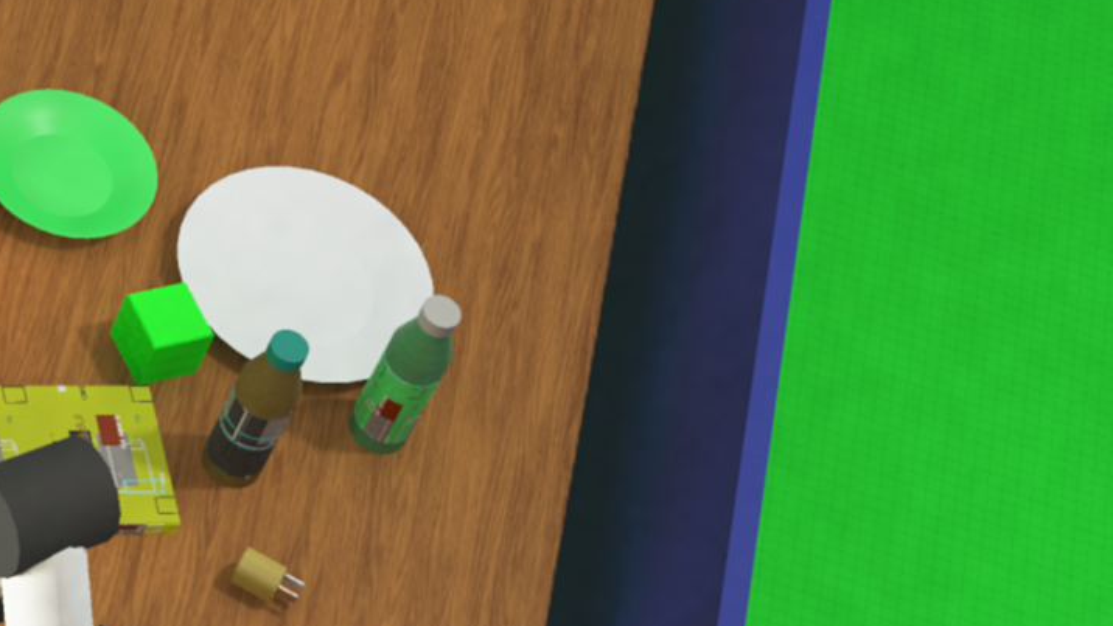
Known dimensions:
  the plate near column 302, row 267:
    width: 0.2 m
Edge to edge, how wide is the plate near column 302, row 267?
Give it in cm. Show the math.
Actual size = 20.0 cm (from the question)
So the width is 20.0 cm.
